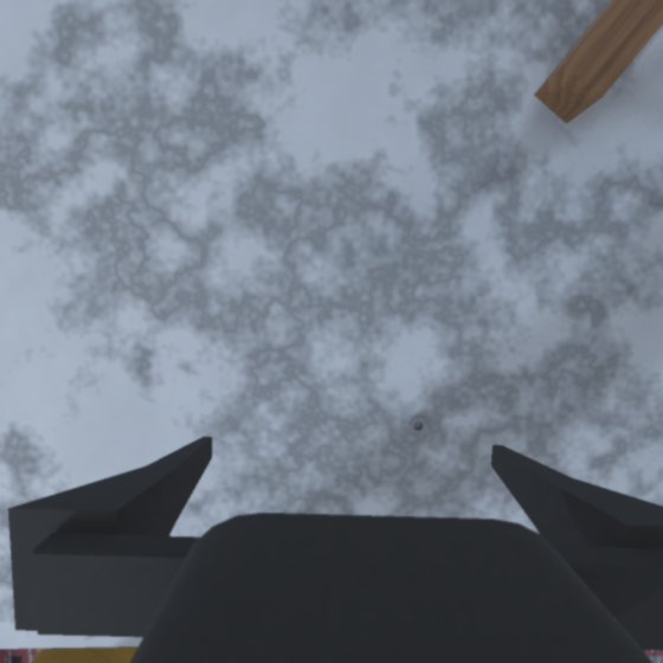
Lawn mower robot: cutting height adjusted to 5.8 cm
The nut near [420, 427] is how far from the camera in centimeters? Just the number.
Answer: 26.2
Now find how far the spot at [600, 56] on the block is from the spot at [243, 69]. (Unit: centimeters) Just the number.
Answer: 20.7
